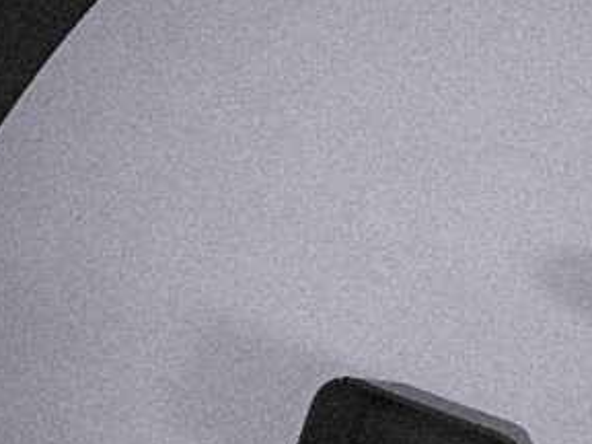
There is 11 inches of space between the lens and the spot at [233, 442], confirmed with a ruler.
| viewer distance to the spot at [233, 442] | 11 inches |
